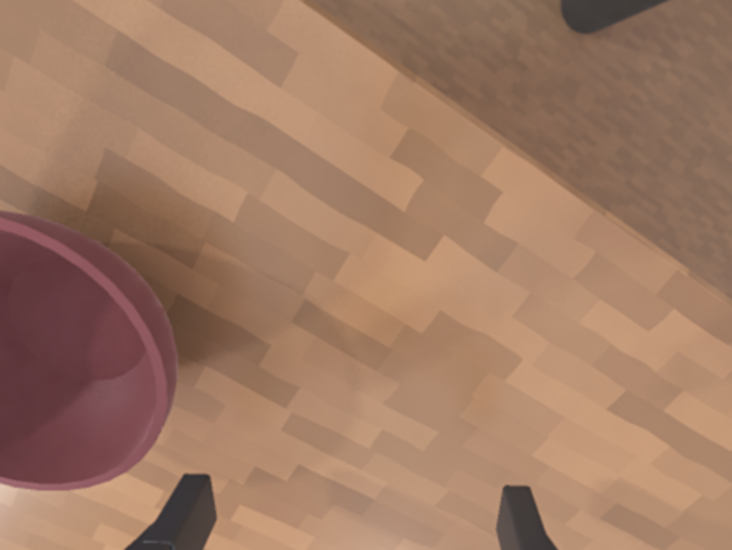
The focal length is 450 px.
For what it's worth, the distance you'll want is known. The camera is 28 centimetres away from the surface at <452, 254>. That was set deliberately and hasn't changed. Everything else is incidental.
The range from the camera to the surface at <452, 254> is 28 centimetres.
